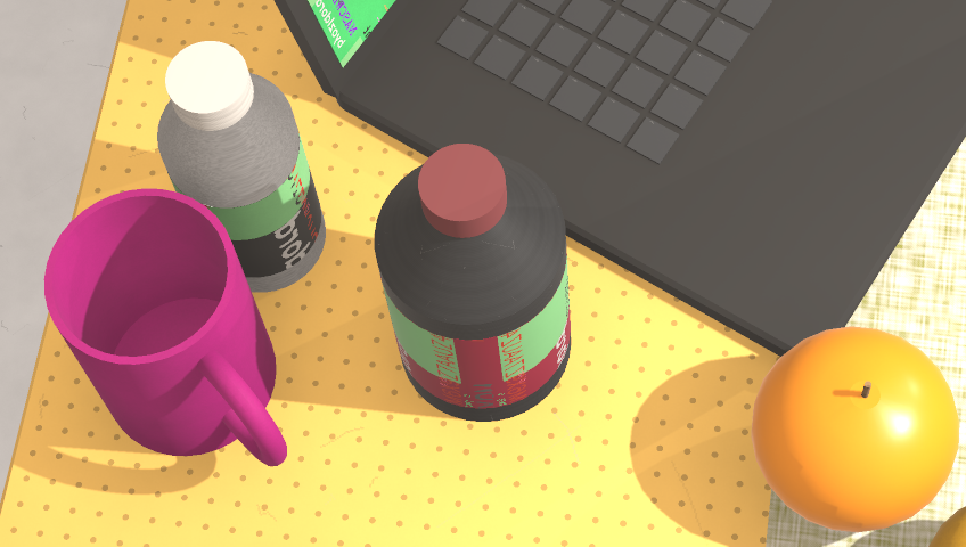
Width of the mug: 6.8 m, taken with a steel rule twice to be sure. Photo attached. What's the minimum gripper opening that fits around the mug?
Roughly 6.8 centimeters. The 6.8 m figure must have the wrong number or unit.

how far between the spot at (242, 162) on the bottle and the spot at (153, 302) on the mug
about 10.6 centimeters

